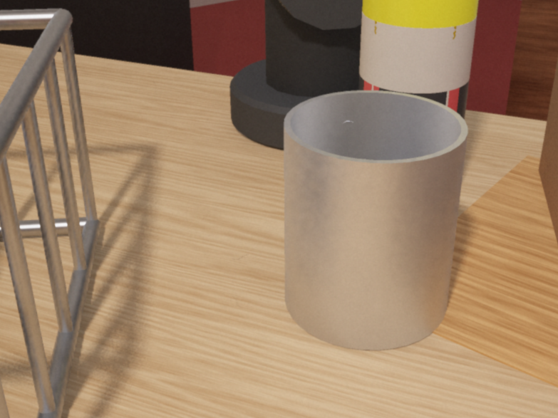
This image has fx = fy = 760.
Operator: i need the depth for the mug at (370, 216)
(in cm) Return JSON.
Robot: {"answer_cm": 33.3}
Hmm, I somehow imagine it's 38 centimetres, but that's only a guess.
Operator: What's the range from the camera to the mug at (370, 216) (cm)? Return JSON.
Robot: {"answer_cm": 33.3}
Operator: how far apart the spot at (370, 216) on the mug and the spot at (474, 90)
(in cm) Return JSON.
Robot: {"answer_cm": 272.2}
